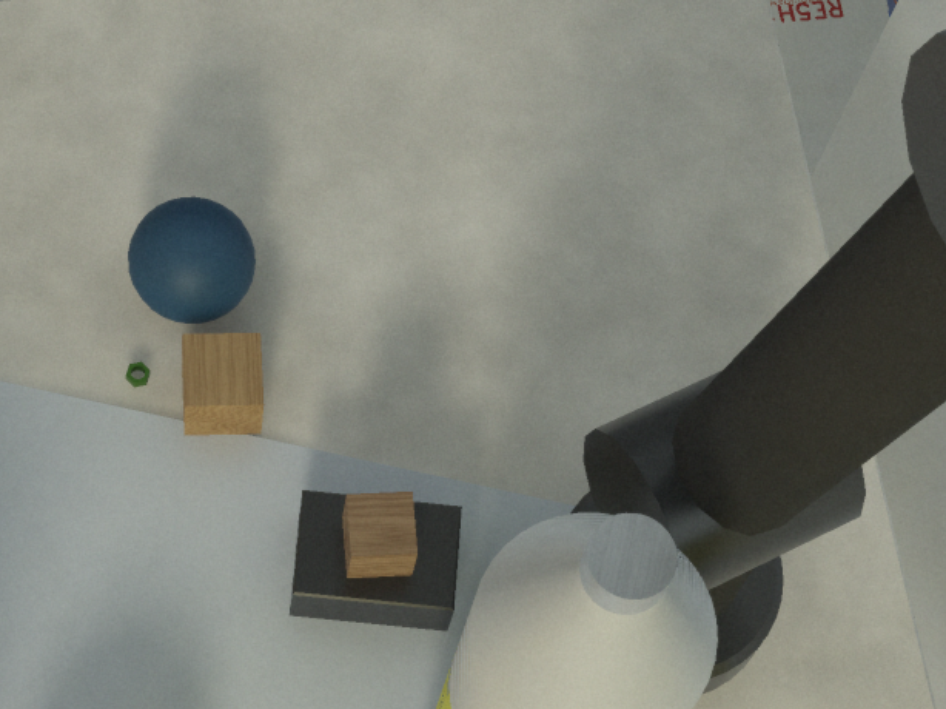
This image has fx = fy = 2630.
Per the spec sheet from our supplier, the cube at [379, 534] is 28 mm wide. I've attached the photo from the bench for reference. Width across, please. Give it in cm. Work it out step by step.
Actual size = 2.8 cm (as stated)
Answer: 2.8 cm
